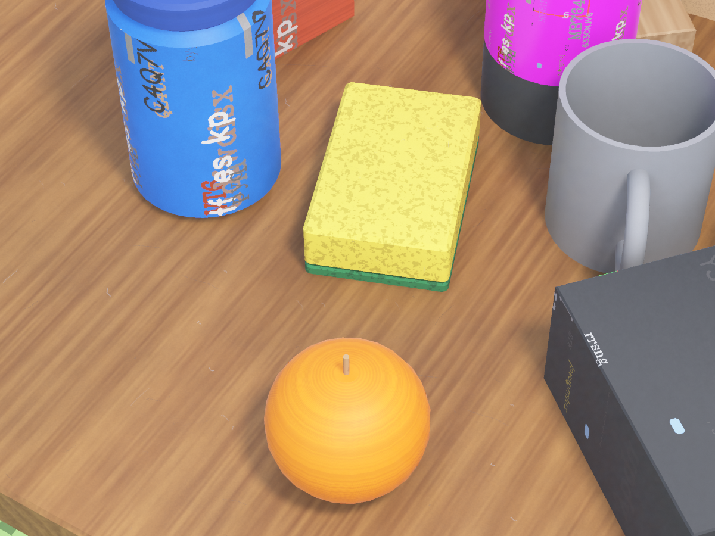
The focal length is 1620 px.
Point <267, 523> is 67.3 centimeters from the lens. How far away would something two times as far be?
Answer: 134.6 centimeters
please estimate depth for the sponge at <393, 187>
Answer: 76.1 centimeters
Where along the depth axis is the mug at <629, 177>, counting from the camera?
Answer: 71 centimeters
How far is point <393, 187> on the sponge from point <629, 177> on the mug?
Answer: 11.4 centimeters
